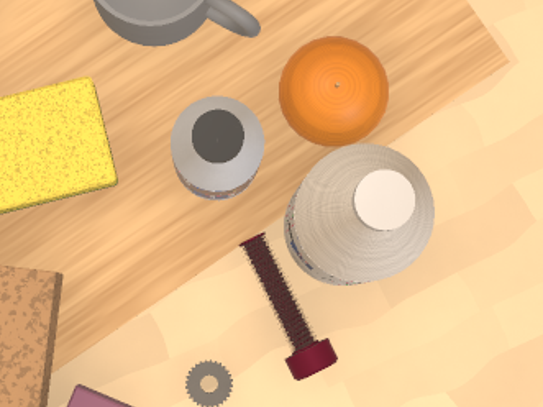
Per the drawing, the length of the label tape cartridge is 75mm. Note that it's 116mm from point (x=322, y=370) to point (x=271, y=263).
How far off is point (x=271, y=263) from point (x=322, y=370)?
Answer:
116mm
